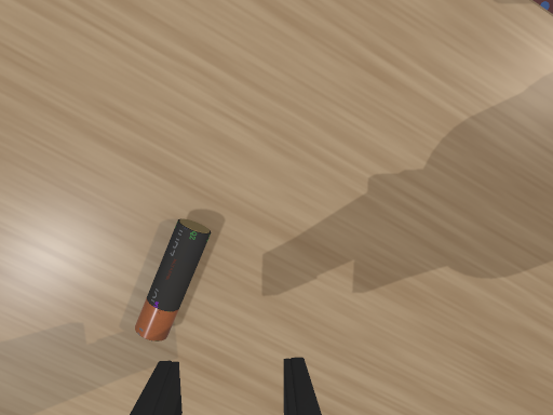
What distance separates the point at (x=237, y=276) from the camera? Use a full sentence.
The point at (x=237, y=276) sits 17.6cm from the camera.
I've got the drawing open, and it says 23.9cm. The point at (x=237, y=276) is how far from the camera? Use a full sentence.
The point at (x=237, y=276) sits 23.9cm from the camera.
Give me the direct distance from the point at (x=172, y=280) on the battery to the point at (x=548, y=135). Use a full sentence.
The distance from the point at (x=172, y=280) on the battery to the point at (x=548, y=135) is 23.1cm.
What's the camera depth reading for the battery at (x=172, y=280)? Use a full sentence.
In camera coordinates, the battery at (x=172, y=280) has a depth of 21.7cm.
